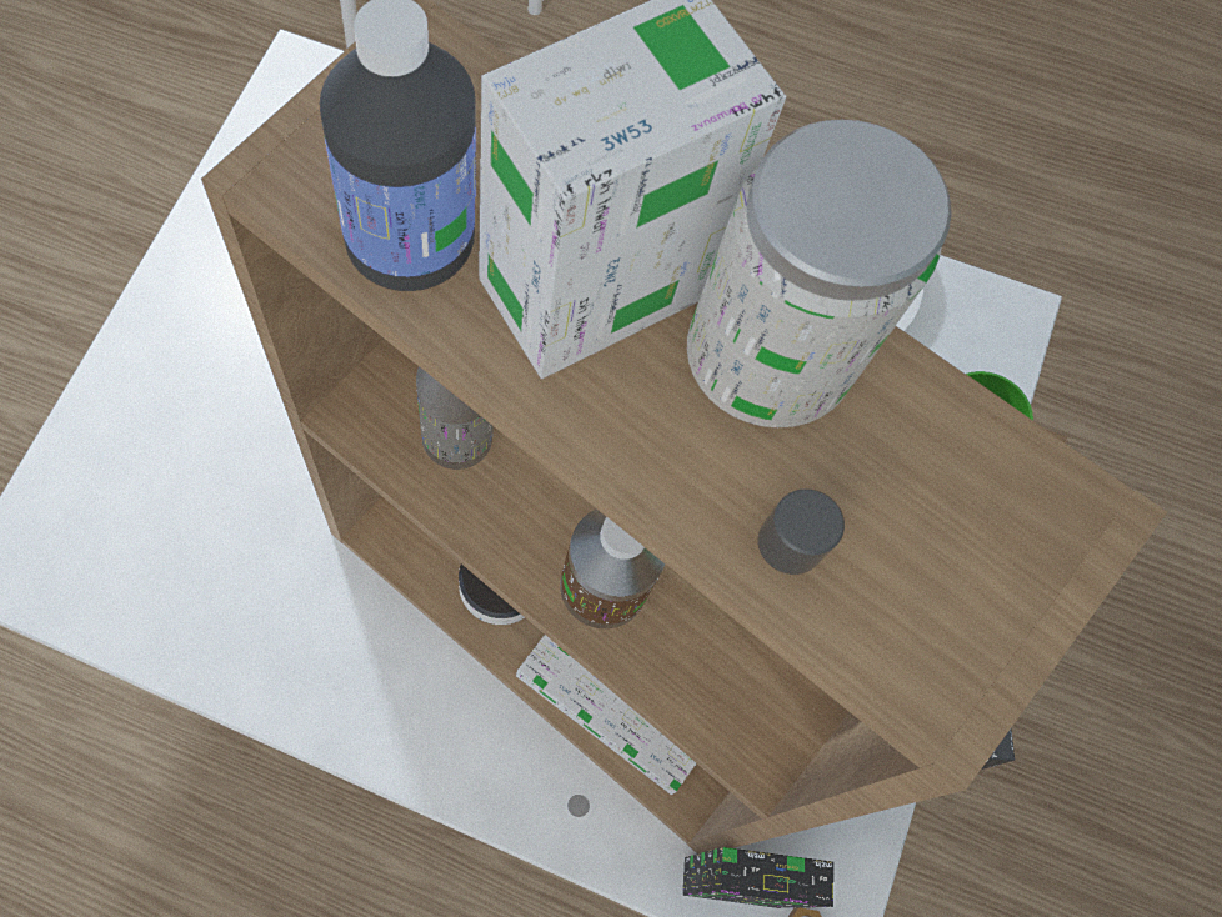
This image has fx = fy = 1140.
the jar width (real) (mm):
81
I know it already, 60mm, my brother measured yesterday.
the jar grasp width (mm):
60
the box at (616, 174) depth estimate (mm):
322
